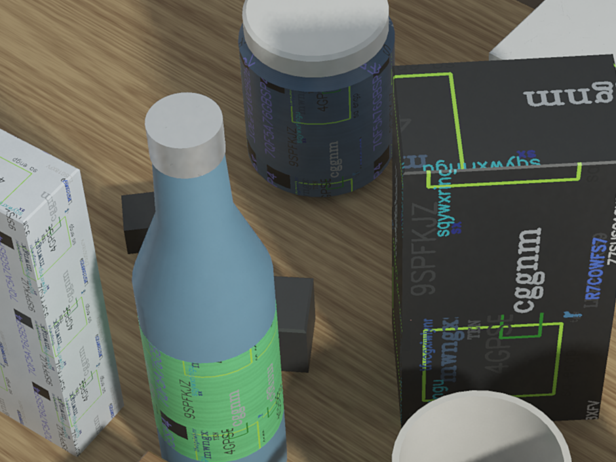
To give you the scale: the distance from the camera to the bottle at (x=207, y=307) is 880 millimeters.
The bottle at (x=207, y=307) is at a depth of 880 millimeters.
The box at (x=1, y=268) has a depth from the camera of 928 millimeters.
